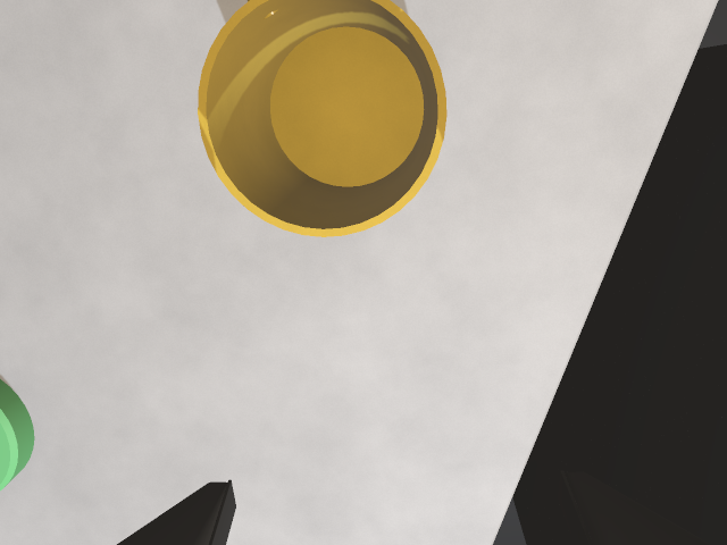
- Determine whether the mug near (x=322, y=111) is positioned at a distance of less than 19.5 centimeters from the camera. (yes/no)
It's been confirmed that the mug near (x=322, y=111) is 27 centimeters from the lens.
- No
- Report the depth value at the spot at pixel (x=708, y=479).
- Roughly 60.6 centimeters
